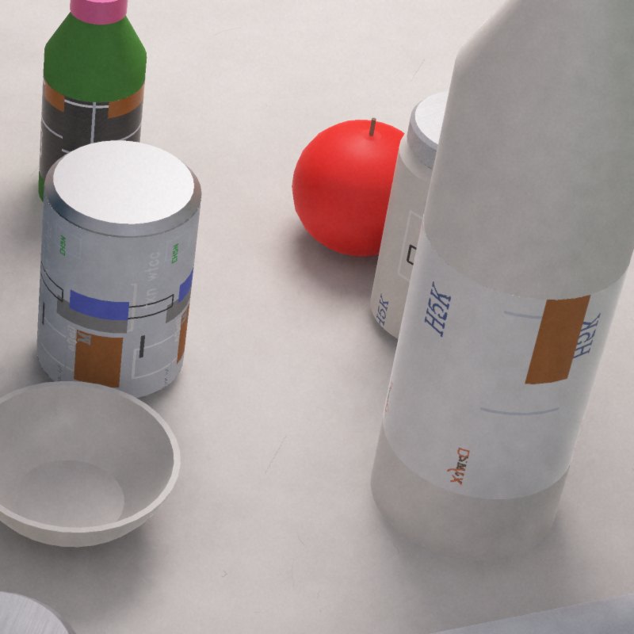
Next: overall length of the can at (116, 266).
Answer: Roughly 118 millimeters at its longest.
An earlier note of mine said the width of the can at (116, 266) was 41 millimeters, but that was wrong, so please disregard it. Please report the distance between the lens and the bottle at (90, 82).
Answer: 1008 millimeters, roughly.
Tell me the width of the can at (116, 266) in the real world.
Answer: 72 millimeters wide.
